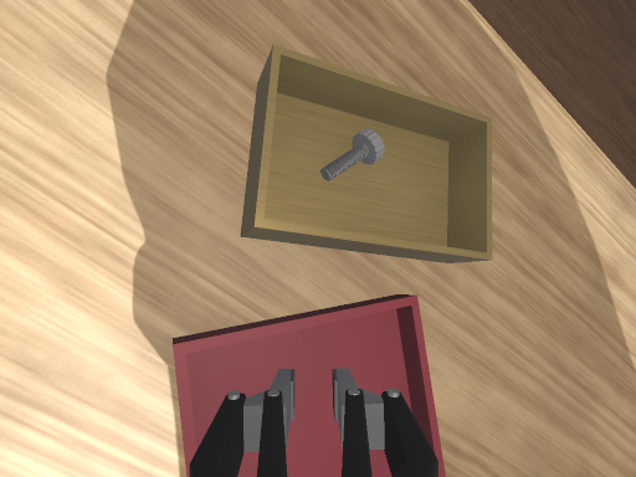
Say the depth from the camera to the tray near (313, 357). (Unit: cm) 18 centimeters
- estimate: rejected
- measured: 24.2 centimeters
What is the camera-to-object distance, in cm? 24.2 centimeters
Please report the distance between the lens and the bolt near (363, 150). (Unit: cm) 25.6 centimeters
